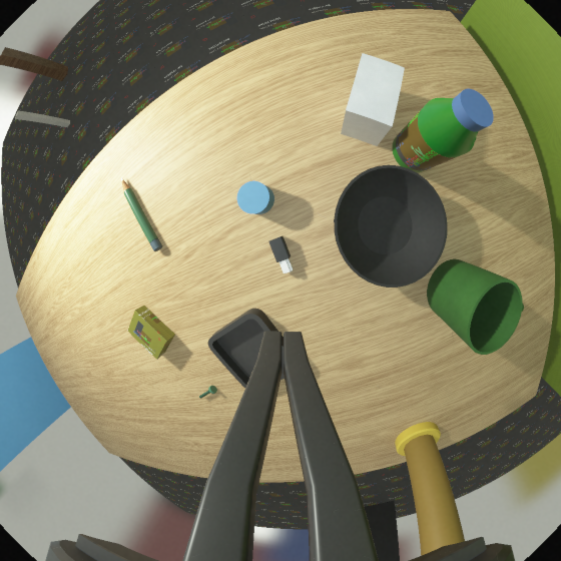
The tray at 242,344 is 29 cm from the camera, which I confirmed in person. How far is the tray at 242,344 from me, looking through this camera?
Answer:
29 cm
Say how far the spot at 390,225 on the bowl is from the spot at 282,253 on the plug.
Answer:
Roughly 12 cm
